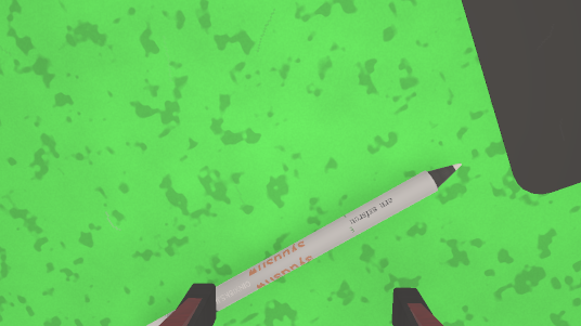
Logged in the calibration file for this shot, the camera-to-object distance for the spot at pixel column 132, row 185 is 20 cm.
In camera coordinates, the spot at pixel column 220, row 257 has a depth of 20 cm.
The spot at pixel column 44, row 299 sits 21 cm from the camera.
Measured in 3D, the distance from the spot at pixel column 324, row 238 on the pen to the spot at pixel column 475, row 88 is 11 cm.
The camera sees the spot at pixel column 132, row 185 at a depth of 20 cm.
